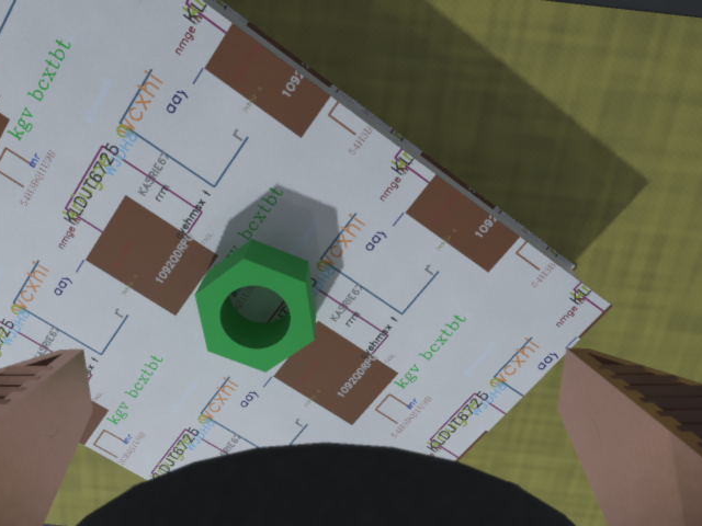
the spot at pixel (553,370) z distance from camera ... 24.9 centimetres
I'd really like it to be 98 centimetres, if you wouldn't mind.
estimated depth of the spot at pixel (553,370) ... 24.9 centimetres
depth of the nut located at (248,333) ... 19.4 centimetres
